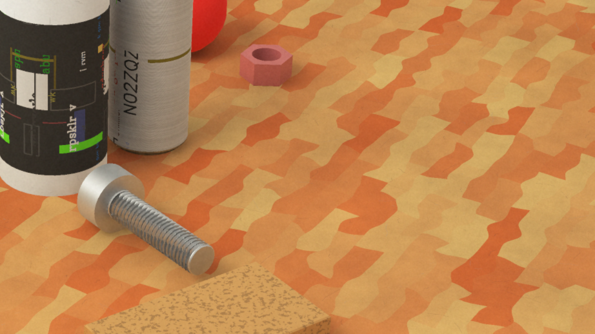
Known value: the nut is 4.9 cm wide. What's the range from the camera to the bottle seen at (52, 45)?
145.6 cm
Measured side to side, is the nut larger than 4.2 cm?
Yes
